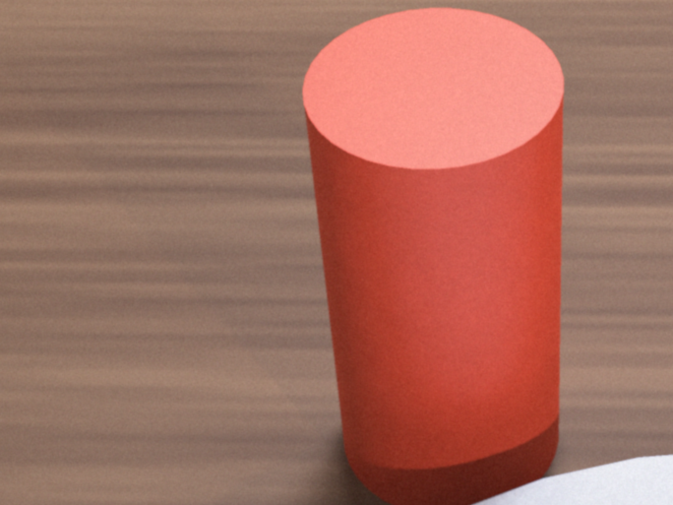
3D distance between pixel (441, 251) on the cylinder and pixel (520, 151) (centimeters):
1.6
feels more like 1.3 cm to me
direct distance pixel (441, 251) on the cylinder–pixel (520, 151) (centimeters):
1.6
